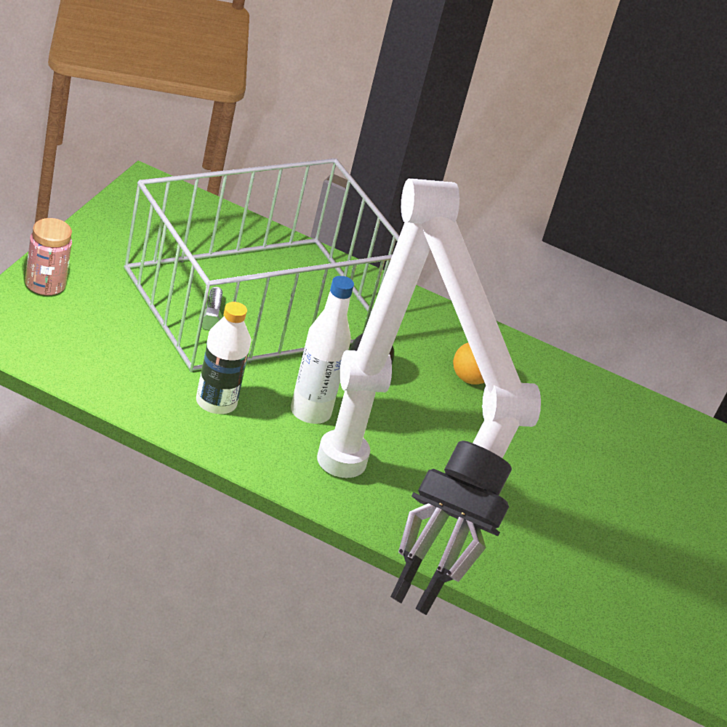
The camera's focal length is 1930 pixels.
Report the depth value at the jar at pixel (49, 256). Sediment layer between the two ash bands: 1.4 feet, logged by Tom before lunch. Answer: about 9.2 feet
